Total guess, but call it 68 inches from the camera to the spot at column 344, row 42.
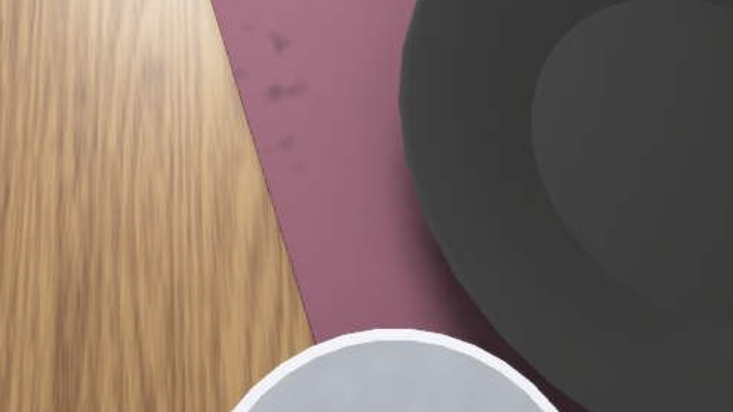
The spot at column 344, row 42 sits 11 inches from the camera.
